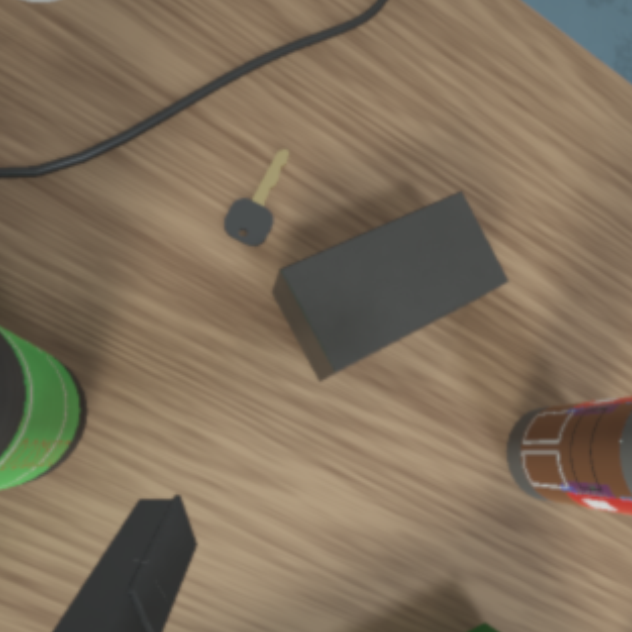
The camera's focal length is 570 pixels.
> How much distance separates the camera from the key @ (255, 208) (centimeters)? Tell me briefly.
28 cm.
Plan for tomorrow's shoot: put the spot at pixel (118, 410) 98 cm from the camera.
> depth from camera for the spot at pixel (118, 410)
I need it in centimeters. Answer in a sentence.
Its depth is about 25 cm.
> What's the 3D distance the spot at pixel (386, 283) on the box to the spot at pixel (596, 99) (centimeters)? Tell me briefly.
Looks like 20 cm.
